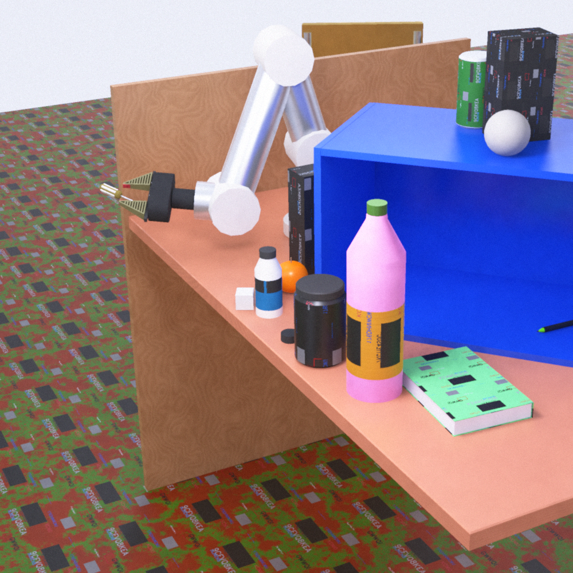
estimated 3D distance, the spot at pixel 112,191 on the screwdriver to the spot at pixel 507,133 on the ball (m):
0.86
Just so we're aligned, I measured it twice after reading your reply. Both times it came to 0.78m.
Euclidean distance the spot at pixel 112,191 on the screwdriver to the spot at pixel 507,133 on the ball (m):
0.78
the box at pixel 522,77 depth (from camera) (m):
1.6
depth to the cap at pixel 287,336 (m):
1.7
